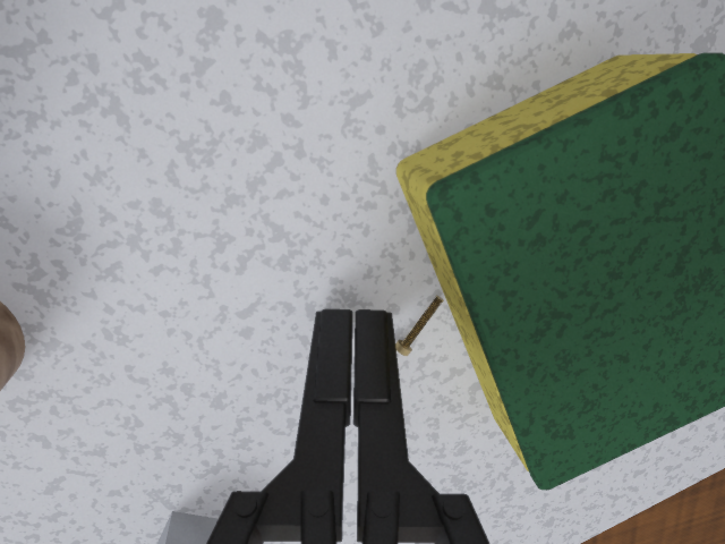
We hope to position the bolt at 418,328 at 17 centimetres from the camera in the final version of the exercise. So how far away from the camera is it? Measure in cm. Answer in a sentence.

The bolt at 418,328 has a depth from the camera of 14.9 centimetres.

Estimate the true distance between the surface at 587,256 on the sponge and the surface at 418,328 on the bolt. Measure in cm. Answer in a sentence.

The vector from the surface at 587,256 on the sponge to the surface at 418,328 on the bolt has a length of 5.6 centimetres.

